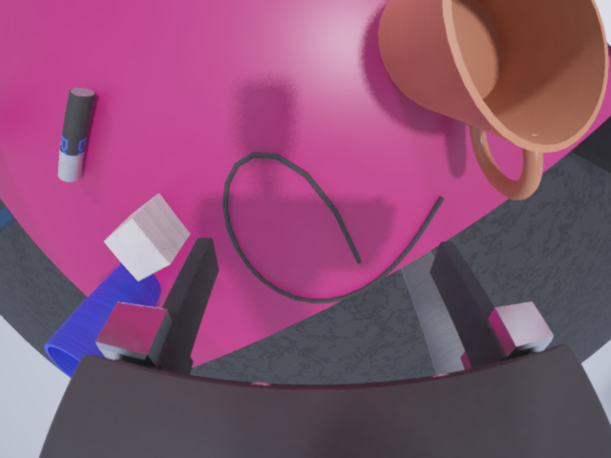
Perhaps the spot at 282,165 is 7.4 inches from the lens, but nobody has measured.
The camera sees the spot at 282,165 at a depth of 6.7 inches.
